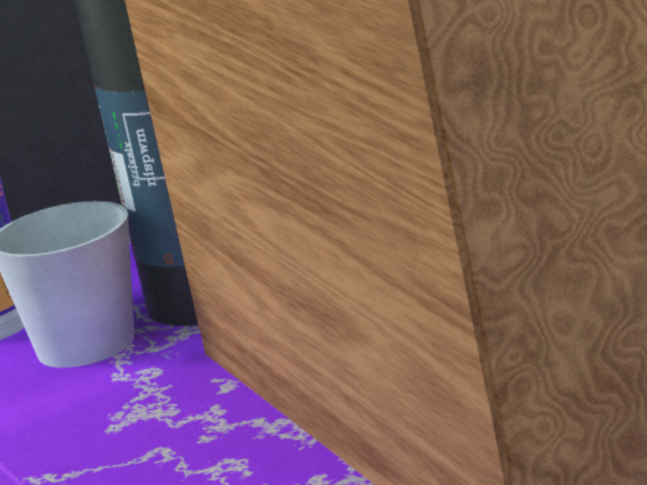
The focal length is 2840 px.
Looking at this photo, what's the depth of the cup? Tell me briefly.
Approximately 1.71 m.
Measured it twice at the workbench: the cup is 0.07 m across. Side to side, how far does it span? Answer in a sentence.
That's given as 0.07 m.
